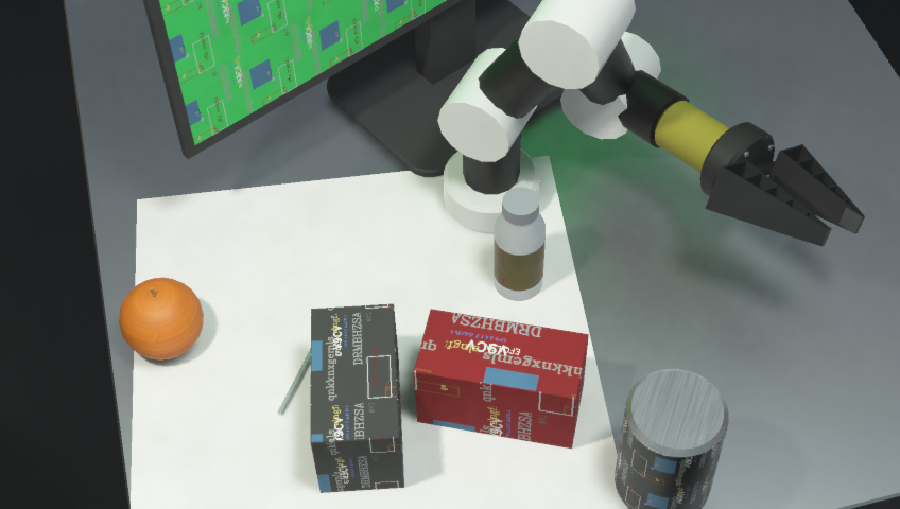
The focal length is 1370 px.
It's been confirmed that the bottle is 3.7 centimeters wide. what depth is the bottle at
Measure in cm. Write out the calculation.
Real size ~ 3.7 cm (as stated)
Edge pixels: (494, 243), (544, 243)
Apparent size = 544 - 494 = 50 px
Depth = focal length * real size / apparent size = 1370 * 3.7 / 50 = 101.4 cm
